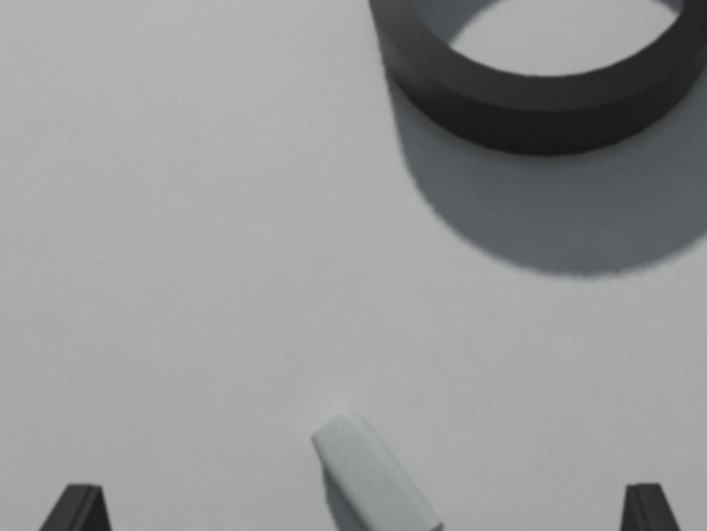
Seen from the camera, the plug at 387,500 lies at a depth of 0.186 m.
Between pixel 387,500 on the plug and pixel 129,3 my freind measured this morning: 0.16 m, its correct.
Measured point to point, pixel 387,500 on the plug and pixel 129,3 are 0.16 m apart.
